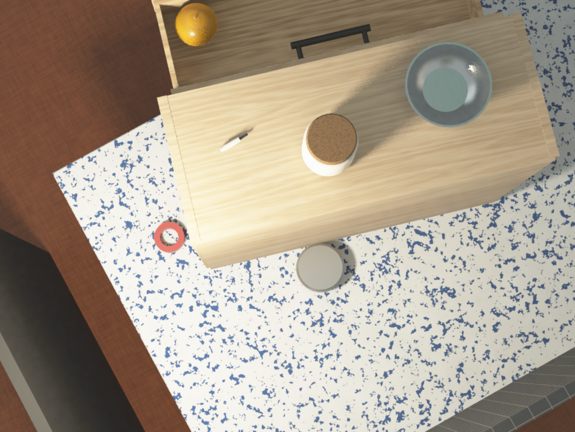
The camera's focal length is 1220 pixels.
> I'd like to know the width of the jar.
0.07 m
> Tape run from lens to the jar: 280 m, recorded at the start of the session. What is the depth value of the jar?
About 1.61 m, going by the photo. Is 280 m a typo?
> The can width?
0.08 m
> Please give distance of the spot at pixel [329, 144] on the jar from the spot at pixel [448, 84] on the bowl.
0.22 m
